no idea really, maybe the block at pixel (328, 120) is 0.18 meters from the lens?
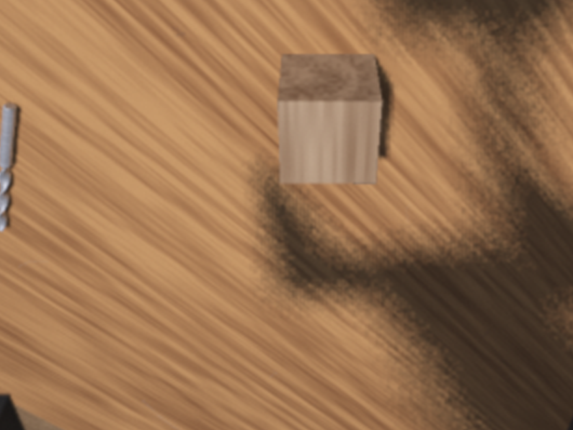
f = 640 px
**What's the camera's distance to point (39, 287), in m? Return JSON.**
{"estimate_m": 0.289}

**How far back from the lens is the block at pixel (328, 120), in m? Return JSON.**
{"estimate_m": 0.189}

